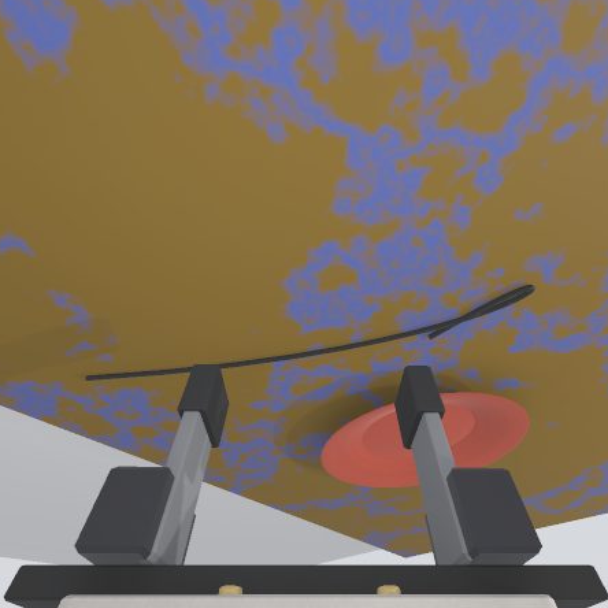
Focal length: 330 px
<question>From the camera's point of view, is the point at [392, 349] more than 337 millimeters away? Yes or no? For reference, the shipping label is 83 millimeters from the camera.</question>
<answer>No.</answer>
